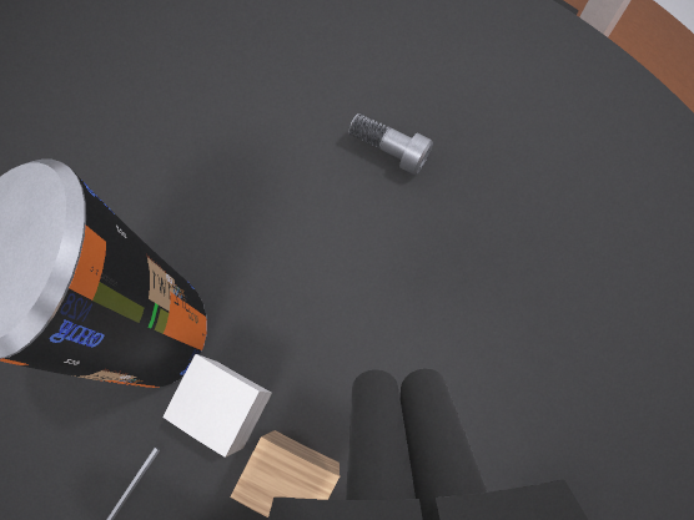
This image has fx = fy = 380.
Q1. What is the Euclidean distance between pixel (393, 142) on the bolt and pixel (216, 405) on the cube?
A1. Approximately 174 millimeters.

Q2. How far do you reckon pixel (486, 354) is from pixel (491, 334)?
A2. 12 millimeters

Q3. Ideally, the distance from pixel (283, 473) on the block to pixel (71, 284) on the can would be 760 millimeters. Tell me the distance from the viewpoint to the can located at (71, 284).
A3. It's roughly 81 millimeters from the lens.

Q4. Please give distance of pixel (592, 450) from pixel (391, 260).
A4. Approximately 172 millimeters.

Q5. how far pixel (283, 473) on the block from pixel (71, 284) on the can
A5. I'd say 109 millimeters.

